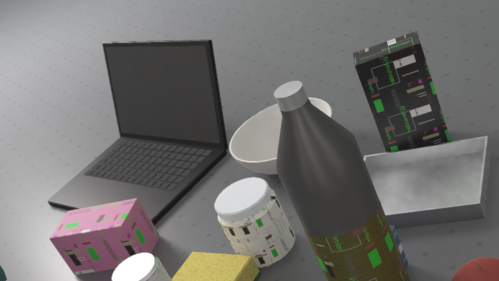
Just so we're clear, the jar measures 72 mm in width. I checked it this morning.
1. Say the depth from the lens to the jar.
915 mm.
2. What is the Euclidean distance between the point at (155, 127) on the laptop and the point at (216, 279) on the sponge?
466 mm.
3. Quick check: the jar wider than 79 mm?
Nope.
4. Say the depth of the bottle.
712 mm.
